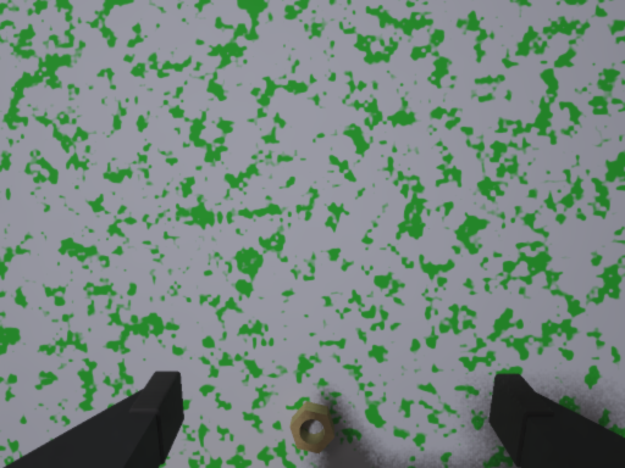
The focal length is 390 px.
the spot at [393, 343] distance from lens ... 19.6 cm.
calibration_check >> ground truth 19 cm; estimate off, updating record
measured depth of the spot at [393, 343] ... 19 cm.
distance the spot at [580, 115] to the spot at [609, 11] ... 5 cm.
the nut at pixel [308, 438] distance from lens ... 18.8 cm.
